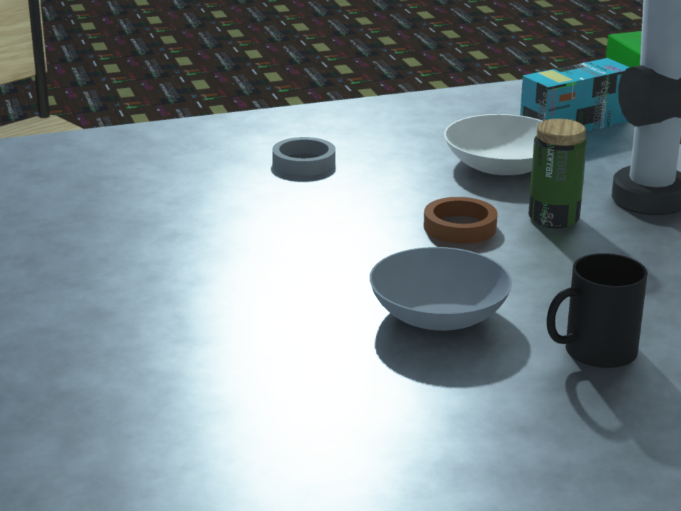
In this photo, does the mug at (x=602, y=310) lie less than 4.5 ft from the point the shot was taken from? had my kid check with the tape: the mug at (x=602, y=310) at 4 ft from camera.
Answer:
yes
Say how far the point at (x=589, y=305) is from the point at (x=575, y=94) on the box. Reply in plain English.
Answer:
1.9 ft
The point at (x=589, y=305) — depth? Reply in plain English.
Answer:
It's 4 ft away.
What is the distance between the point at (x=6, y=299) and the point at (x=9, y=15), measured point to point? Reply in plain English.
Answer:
It comes to 4.6 ft.
